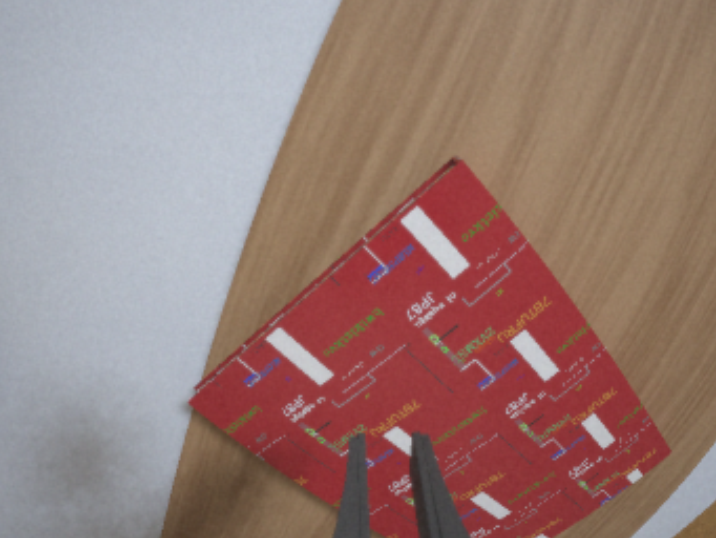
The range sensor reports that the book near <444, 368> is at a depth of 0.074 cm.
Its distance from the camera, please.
0.074 cm can't be right. It looks like about 18.9 cm.
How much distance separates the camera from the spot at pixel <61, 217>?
17.5 cm
